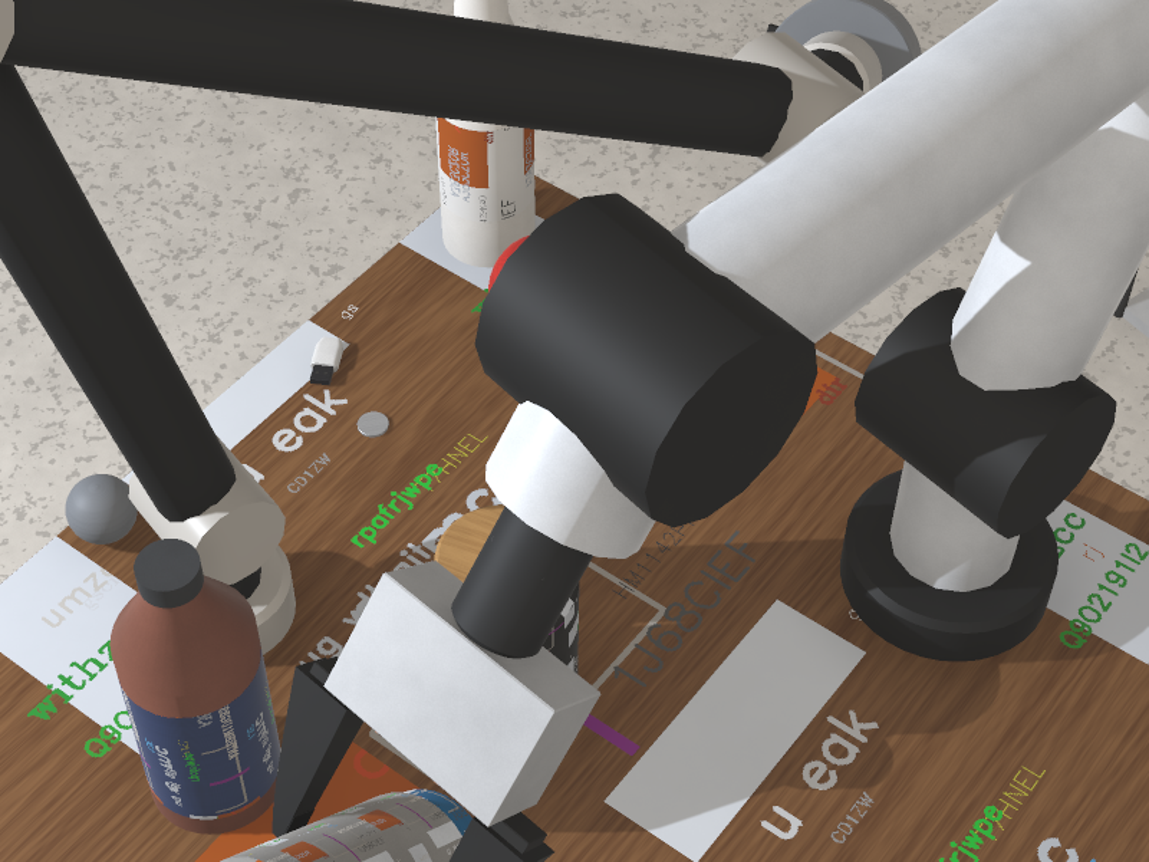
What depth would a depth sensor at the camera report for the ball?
1.146 meters
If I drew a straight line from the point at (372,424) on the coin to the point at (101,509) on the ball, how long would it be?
0.172 meters
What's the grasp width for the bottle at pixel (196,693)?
0.066 meters
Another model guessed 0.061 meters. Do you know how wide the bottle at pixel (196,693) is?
0.066 meters
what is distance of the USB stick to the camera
1.257 meters
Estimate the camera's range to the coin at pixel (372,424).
1.231 meters
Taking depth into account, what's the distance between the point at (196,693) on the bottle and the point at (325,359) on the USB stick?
0.342 meters
